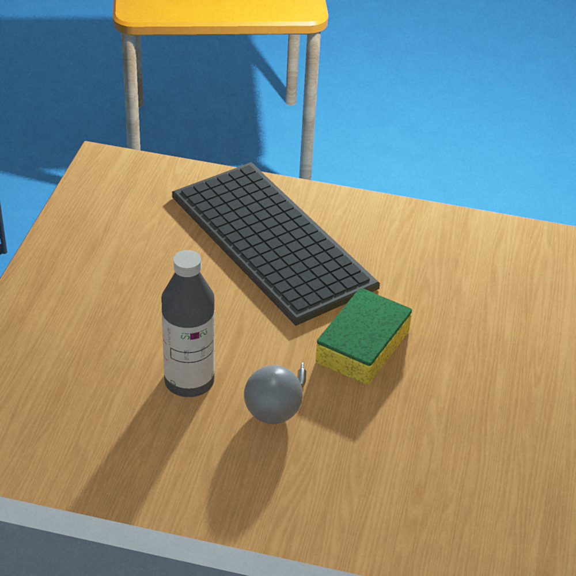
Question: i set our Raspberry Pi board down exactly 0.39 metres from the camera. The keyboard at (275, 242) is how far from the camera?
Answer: Roughly 1.682 metres

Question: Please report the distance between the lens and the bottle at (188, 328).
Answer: Roughly 1.421 metres

